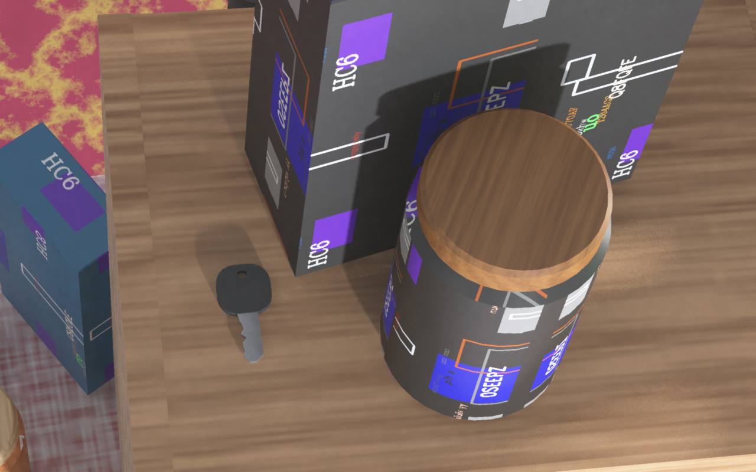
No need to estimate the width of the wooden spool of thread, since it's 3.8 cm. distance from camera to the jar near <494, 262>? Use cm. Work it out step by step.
Physical size ≈ 7.4 cm
Opposite edges: (397, 242), (592, 286)
Size in pixels = √((592 − 397)² + (286 − 242)²) = 200 px
Focal length ≈ 2060 px
Depth = focal length × physical size ÷ size in pixels = 2060 × 7.4 ÷ 200 = 76.2 cm
